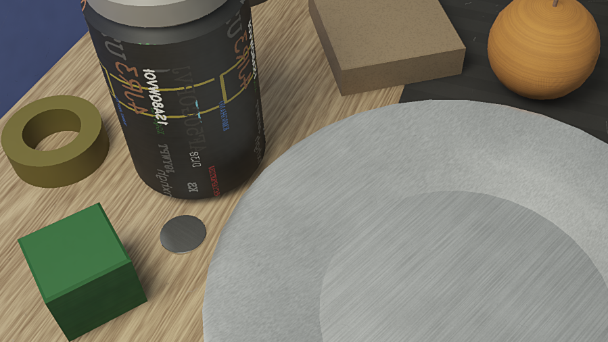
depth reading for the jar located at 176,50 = 31.1 centimeters
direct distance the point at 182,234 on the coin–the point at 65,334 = 7.5 centimeters
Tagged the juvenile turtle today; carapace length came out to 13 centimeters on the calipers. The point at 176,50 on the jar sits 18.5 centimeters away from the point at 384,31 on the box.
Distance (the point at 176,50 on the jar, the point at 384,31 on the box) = 18.5 centimeters
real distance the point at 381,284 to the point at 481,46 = 20.7 centimeters
